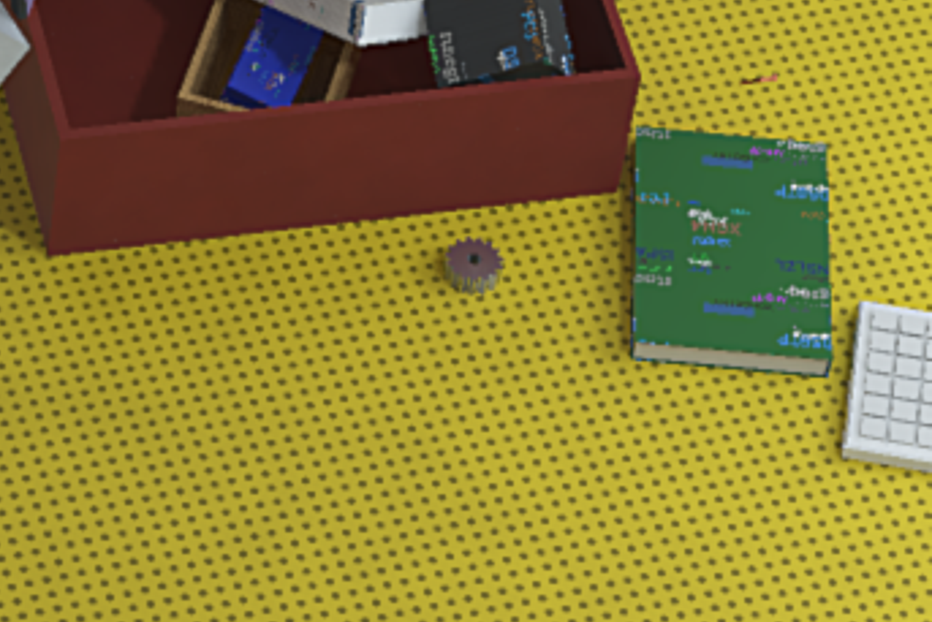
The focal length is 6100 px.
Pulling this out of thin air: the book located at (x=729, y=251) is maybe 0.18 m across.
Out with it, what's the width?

0.13 m

